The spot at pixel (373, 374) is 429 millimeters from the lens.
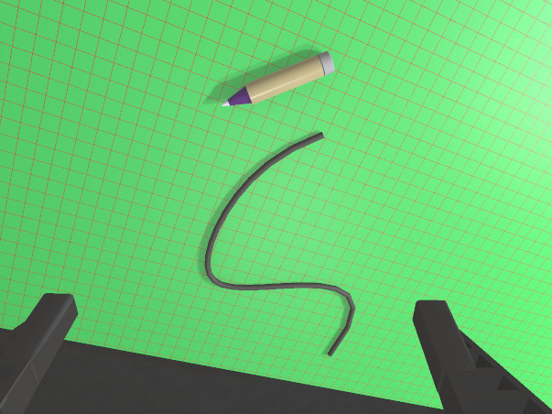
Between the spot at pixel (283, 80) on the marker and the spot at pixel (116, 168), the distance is 124 millimeters.
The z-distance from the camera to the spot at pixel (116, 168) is 304 millimeters.
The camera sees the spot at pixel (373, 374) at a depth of 429 millimeters.
